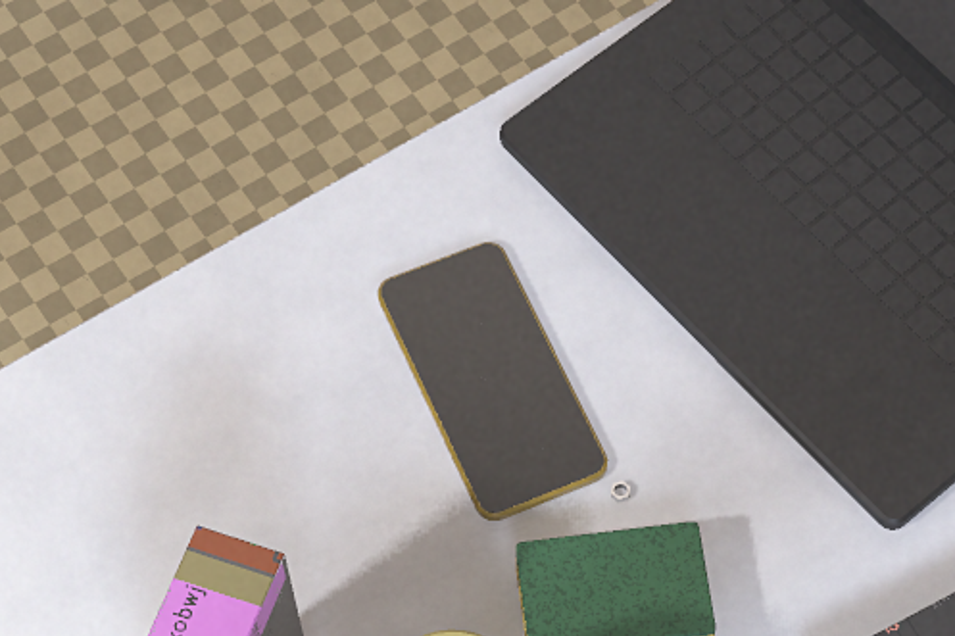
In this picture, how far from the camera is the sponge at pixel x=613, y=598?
Approximately 131 centimeters.

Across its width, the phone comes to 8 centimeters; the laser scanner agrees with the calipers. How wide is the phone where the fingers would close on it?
It's 8 centimeters.

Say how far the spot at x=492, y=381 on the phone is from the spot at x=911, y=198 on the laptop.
I get 27 centimeters.

